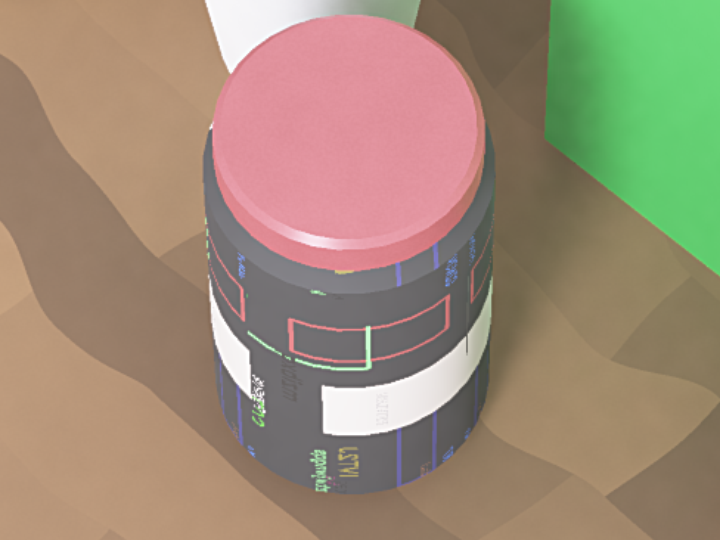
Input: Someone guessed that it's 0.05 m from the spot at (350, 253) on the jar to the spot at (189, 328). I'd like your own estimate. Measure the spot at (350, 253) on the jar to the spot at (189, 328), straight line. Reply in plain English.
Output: The segment joining the spot at (350, 253) on the jar and the spot at (189, 328) has a length of 0.15 m.
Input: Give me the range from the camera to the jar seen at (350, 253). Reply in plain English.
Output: The camera sees the jar seen at (350, 253) at a depth of 1.4 m.
